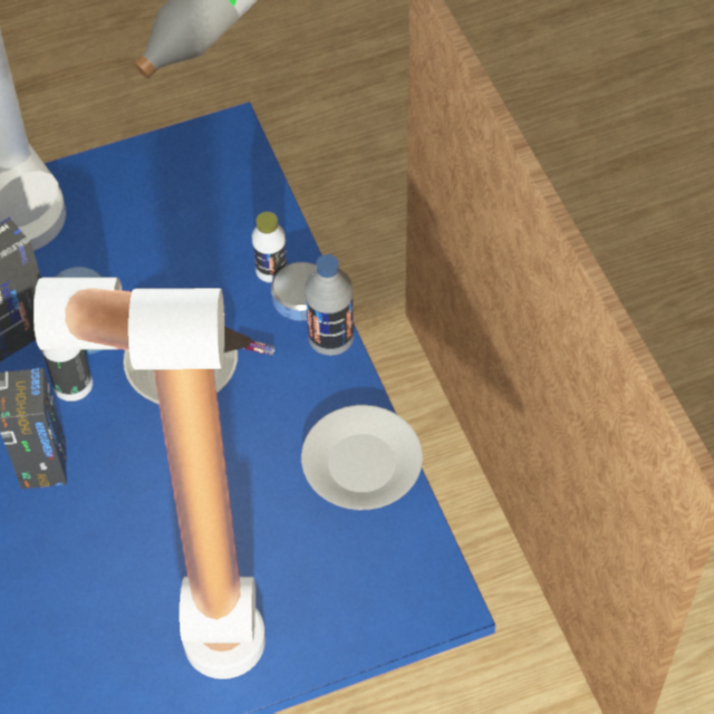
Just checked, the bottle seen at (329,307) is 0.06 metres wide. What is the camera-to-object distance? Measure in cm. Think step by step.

True size = 6.0 cm, as given
Edges: (305, 305), (351, 303)
Size in pixels = sqrt((351 - 305)**2 + (305 - 303)**2) = 46 px
Focal length ~ 1690 px
Distance from the camera = focal length * true size / size in pixels = 1690 * 6.0 / 46 = 220.4 cm
